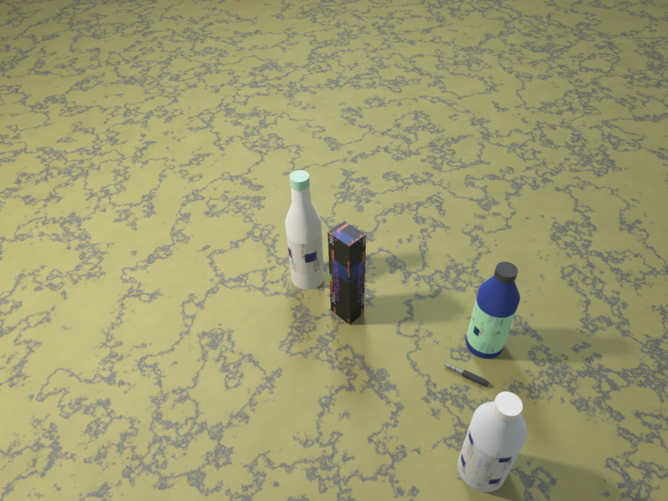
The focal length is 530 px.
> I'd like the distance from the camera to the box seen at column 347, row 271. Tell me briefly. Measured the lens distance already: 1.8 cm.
1.8 cm can't be right. It looks like about 80 cm.
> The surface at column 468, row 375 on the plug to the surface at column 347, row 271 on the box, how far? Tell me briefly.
Roughly 25 cm in a straight line.
